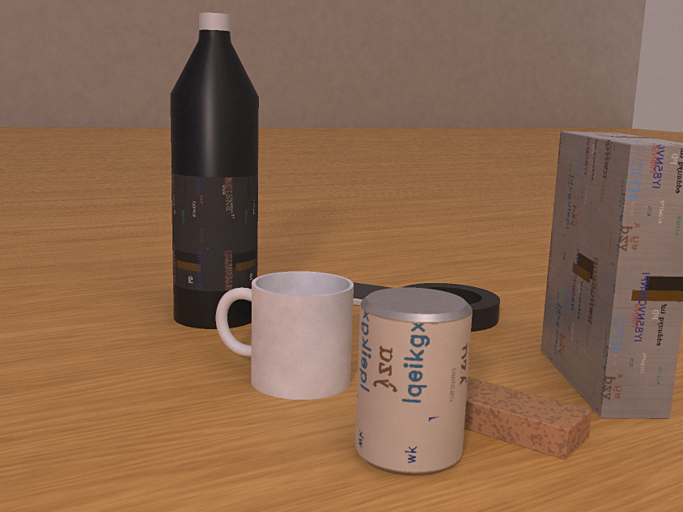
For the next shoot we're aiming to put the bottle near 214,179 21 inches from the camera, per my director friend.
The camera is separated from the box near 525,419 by 21.9 inches.
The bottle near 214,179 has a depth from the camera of 30.6 inches.
